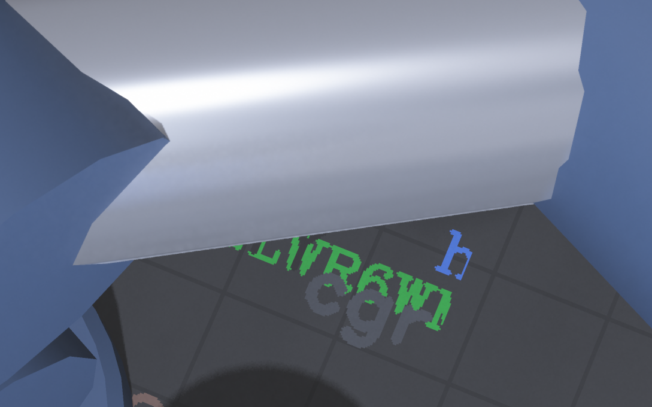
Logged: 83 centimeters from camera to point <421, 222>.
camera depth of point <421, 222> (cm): 83
